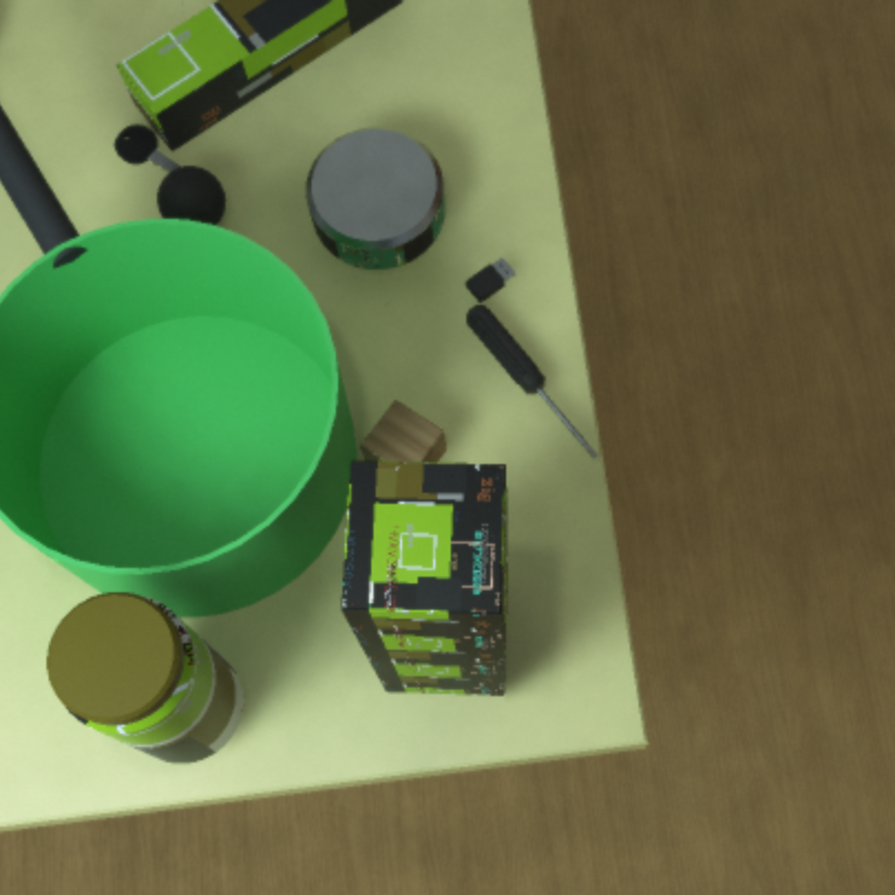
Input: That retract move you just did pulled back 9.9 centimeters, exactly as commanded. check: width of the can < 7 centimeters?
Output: no
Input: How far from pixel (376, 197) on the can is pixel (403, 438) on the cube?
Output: about 15.8 centimeters
